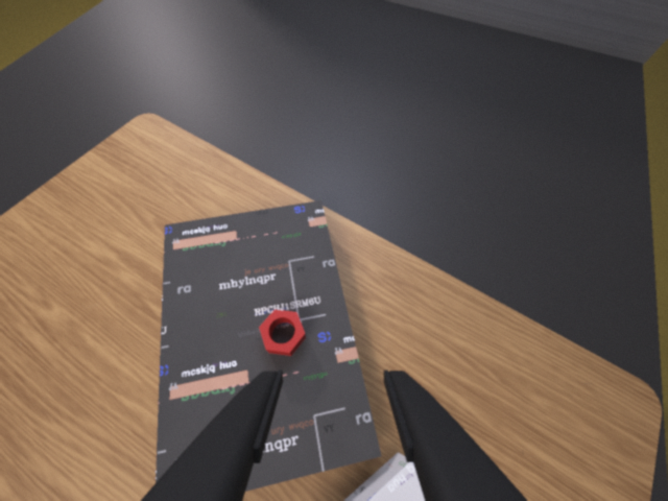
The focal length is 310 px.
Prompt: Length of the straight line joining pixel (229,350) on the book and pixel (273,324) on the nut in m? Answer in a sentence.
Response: Taking depth into account, pixel (229,350) on the book and pixel (273,324) on the nut are 0.034 metres apart.

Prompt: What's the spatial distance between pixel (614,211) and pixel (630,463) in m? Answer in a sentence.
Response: As the crow flies, pixel (614,211) to pixel (630,463) is 0.209 metres.

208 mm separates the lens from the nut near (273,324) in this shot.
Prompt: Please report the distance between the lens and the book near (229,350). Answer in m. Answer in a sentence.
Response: Along the camera's viewing axis, the book near (229,350) is 0.207 metres out.

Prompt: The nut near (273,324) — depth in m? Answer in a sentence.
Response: Along the camera's viewing axis, the nut near (273,324) is 0.208 metres out.

